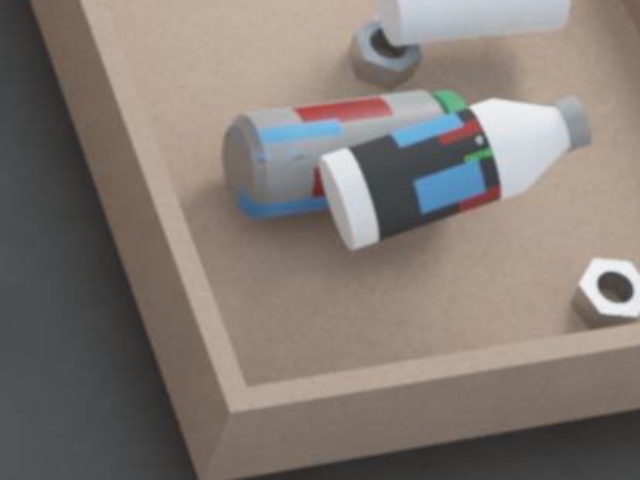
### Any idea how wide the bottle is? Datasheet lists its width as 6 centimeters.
6 centimeters

